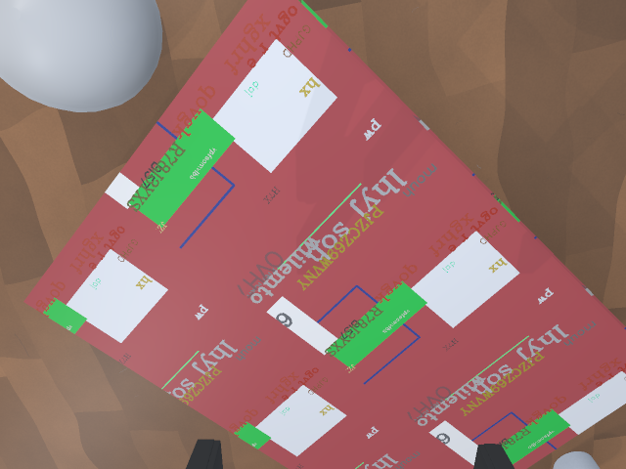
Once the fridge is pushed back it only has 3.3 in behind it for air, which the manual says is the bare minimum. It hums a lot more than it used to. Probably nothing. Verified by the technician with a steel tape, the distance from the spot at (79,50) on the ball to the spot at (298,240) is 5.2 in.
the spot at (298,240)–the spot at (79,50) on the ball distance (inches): 5.2
